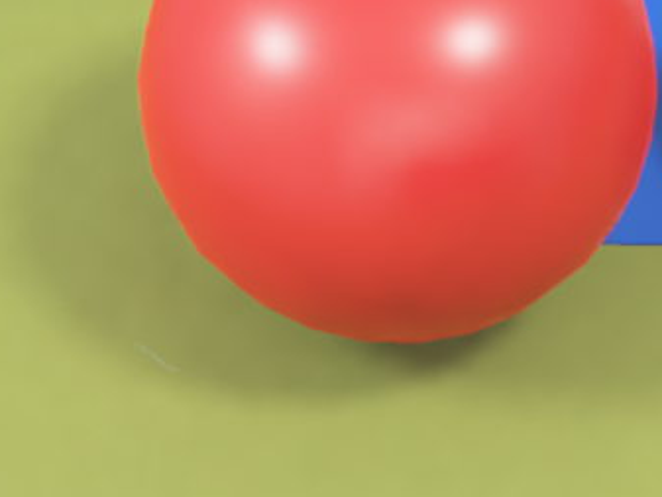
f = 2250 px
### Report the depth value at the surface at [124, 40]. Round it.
42 centimetres

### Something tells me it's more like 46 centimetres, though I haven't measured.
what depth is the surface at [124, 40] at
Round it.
42 centimetres

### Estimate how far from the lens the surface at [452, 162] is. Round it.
32 centimetres

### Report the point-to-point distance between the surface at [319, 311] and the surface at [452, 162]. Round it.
4 centimetres

